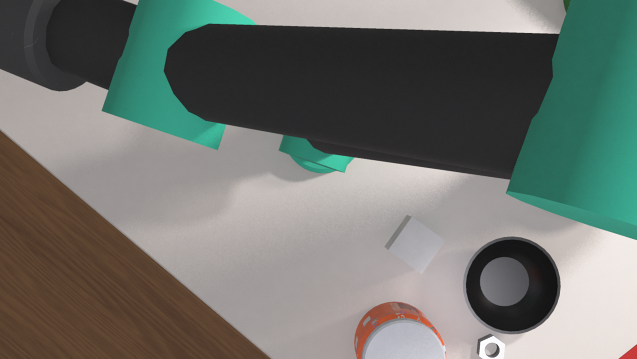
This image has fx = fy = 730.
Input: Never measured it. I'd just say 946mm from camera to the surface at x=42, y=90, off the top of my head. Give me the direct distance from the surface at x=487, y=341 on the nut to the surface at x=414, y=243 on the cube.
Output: 134mm
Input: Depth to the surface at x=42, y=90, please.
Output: 782mm
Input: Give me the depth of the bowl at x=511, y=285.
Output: 777mm
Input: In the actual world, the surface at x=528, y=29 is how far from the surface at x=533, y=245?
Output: 230mm
